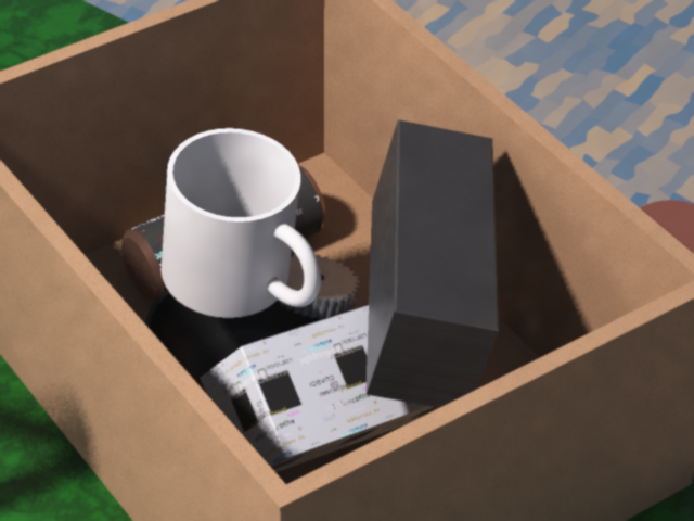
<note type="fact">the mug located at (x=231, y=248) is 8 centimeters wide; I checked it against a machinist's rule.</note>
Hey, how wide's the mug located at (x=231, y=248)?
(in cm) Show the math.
True size = 8.0 cm, as given
There's nothing to calculate: the width is 8.0 cm.
